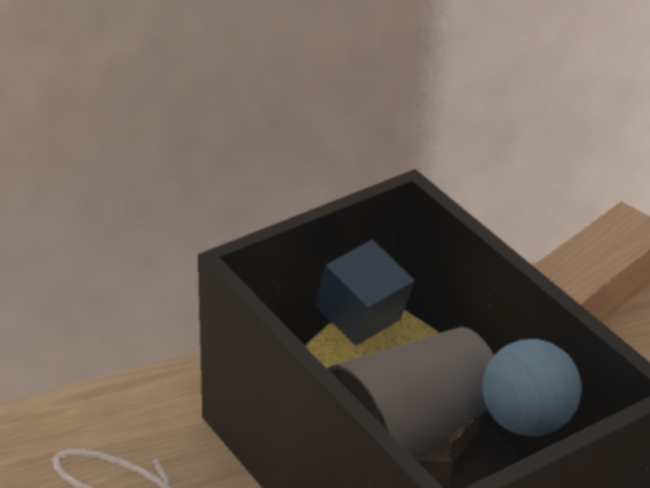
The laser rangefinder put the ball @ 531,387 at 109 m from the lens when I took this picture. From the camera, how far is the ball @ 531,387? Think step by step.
109 m can't be right, so I'll go by the picture.
Actual size ≈ 6.4 cm
Edge pixels: (483, 387), (580, 387)
Apparent size = 580 - 483 = 97 px
Focal length ≈ 1610 px
Depth = focal length · actual size / apparent size = 1610 · 6.4 / 97 = 106.2 cm
